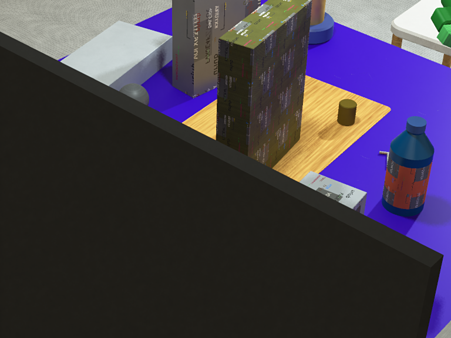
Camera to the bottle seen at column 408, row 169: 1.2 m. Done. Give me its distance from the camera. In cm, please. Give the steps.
Depth ≈ 120.0 cm (from the question)
So the depth is 120.0 cm.
